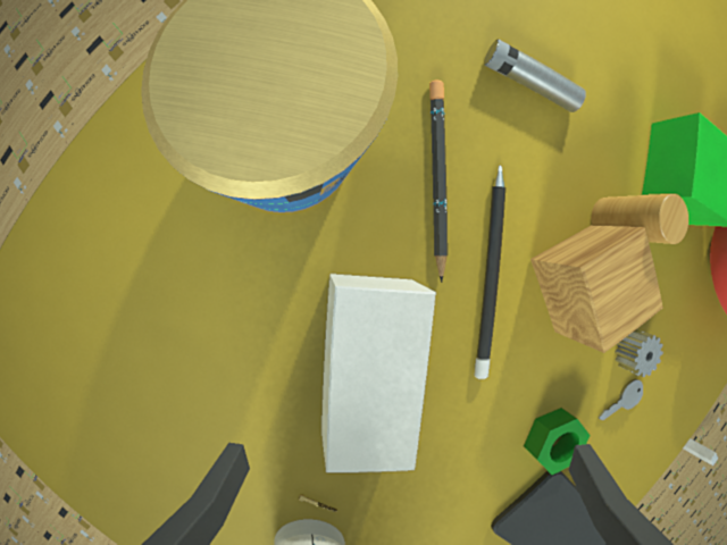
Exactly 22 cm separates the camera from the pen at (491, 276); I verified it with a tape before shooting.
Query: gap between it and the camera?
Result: 22 cm
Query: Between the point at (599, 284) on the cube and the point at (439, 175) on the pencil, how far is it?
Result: 10.3 cm
